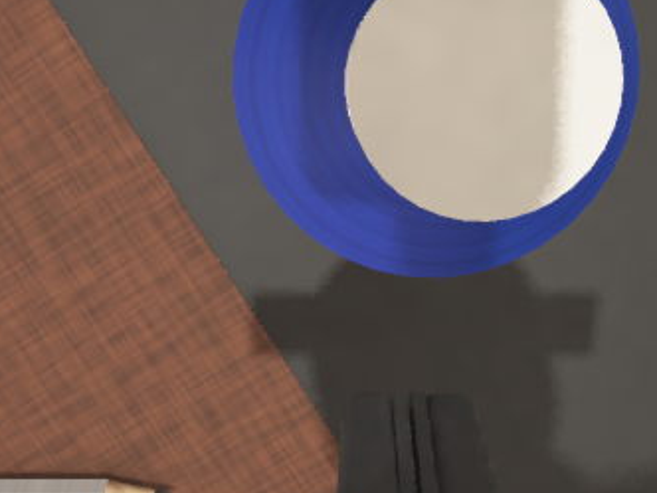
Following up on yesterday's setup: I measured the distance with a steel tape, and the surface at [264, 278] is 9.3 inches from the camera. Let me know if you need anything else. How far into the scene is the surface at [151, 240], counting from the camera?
The depth is 9.2 inches.
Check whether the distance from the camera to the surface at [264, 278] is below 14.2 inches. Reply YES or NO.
YES
